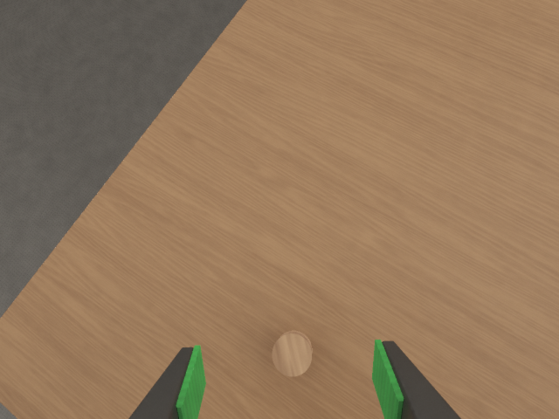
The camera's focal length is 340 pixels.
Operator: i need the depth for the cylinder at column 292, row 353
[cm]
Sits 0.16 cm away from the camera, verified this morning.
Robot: Roughly 22.3 cm. The 0.16 cm figure must have the wrong number or unit.
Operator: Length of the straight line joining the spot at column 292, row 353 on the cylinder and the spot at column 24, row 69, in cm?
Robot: 189.9 cm
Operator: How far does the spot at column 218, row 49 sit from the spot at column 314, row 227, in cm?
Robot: 19.4 cm
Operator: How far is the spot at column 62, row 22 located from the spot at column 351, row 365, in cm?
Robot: 197.9 cm
